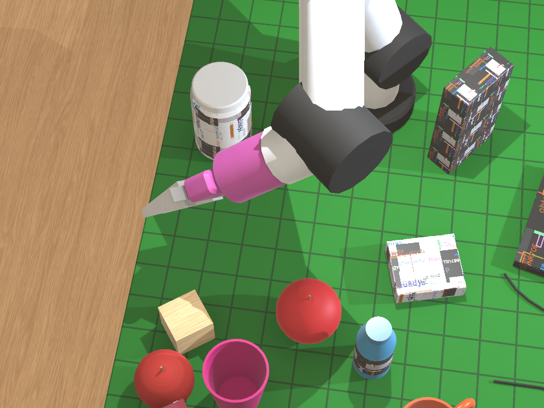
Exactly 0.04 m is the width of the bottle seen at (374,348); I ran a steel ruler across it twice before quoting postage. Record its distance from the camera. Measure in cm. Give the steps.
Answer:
Real size ≈ 4.0 cm, as given
Edge pixels: (356, 343), (393, 352)
Size in pixels = √((393 - 356)² + (352 - 343)²) = 38 px
Focal length ≈ 1110 px
Depth = focal length × real size / size in pixels = 1110 × 4.0 / 38 = 116.8 cm
